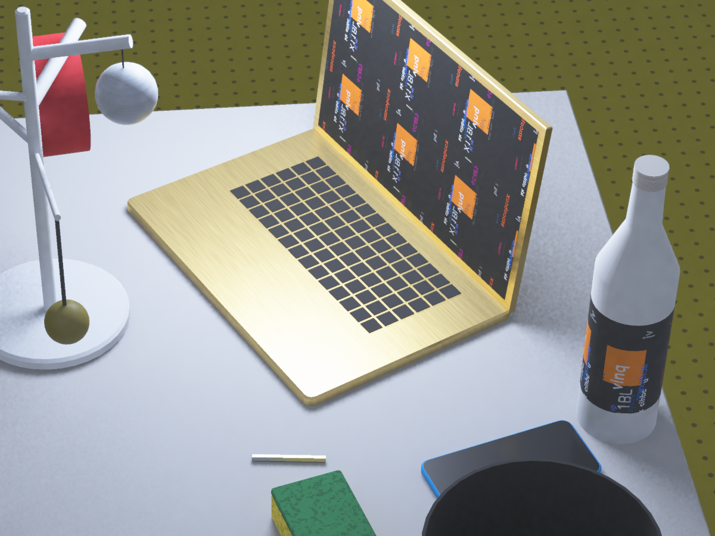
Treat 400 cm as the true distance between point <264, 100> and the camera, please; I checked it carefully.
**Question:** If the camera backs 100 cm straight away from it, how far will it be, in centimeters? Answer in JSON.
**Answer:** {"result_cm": 500}

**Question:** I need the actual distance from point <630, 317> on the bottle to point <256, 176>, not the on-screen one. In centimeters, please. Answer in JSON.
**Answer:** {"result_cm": 54}

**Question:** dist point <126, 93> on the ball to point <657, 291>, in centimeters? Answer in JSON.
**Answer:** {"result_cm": 50}

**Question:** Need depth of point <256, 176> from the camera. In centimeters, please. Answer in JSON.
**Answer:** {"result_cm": 229}

